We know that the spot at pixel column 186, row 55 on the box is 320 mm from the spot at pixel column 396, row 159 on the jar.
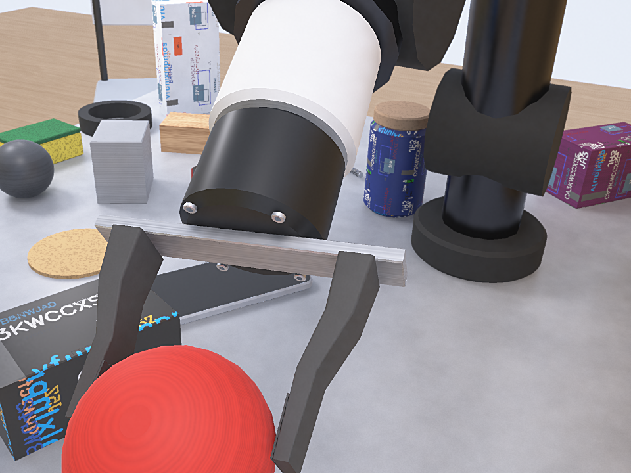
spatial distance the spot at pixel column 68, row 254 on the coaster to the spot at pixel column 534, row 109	335 mm
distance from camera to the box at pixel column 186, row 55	720 mm
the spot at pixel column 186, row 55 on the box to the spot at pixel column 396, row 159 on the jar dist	320 mm
